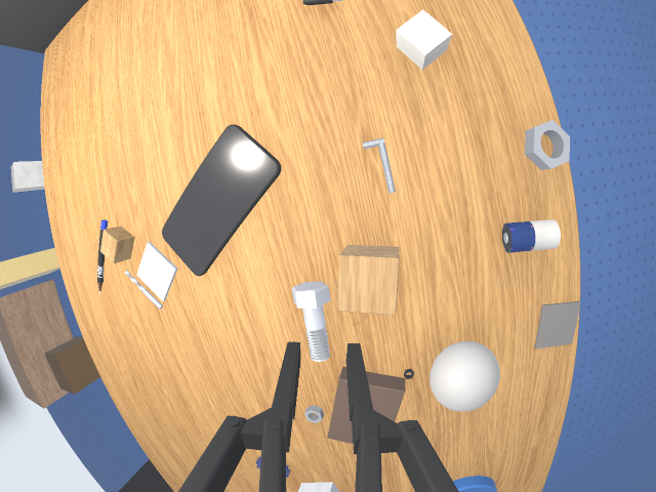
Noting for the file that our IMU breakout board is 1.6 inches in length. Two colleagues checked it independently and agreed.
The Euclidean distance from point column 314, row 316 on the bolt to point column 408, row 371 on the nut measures 4.5 inches.
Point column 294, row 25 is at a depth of 9.5 inches.
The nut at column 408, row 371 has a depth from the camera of 11 inches.
